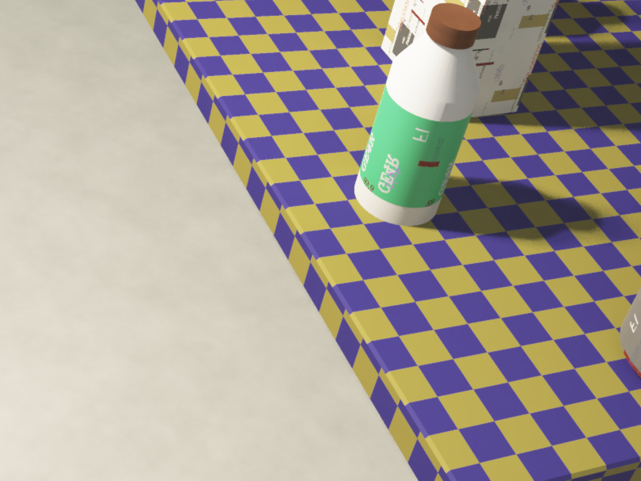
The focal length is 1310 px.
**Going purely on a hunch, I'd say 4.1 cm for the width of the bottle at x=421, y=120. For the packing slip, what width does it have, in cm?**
approx. 5.4 cm

